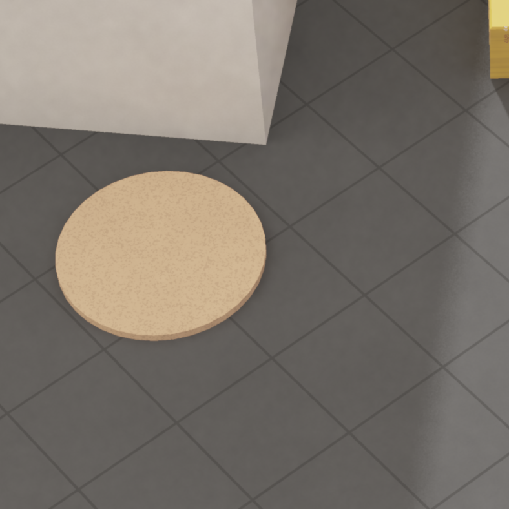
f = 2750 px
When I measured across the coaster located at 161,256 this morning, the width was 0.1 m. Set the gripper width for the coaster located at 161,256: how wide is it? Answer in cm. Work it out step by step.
Actual size = 10.0 cm (given)
Answer: 10.0 cm
